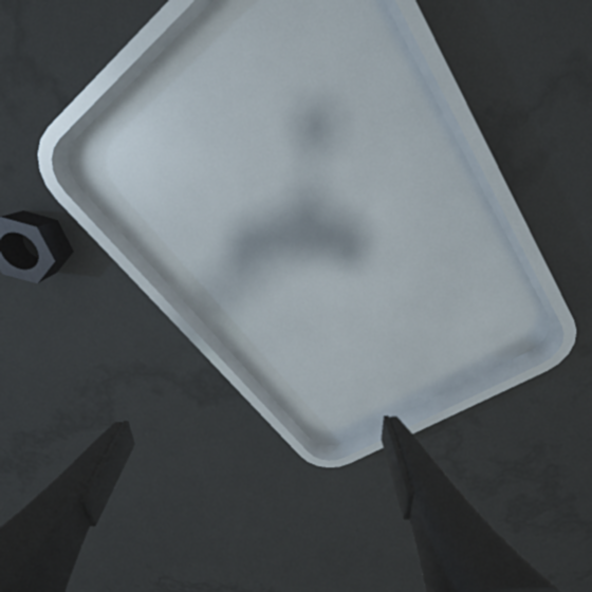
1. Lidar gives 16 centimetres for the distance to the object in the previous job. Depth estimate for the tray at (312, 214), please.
19 centimetres.
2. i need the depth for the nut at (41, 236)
18.7 centimetres.
